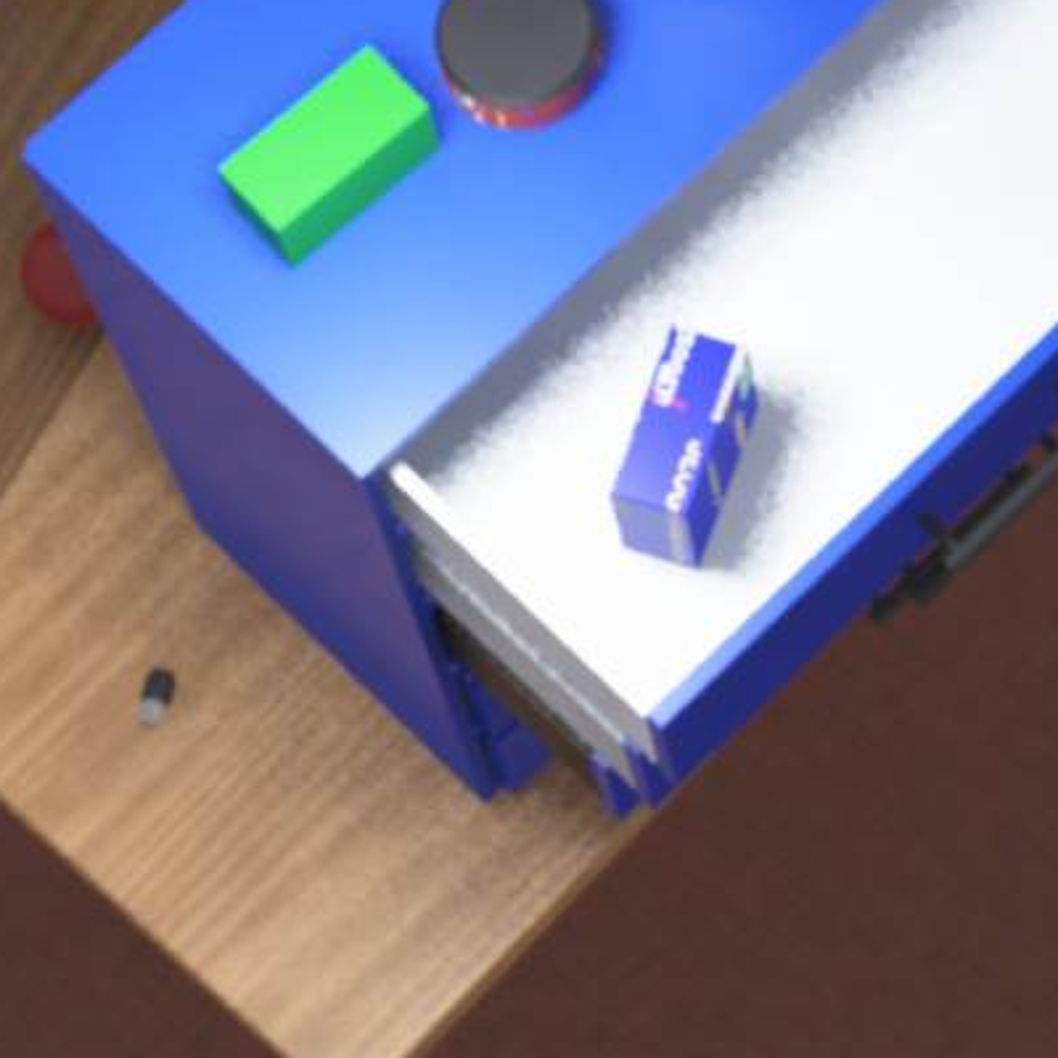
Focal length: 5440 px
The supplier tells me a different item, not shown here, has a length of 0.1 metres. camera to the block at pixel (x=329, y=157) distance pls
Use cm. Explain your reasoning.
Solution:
Real size: about 10.6 cm
Opposite edges: (249, 224), (411, 91)
Size in pixels = sqrt((411 - 249)^2 + (224 - 91)^2) = 210 px
Depth = focal length * real size / size in pixels = 5440 * 10.6 / 210 = 274.6 cm
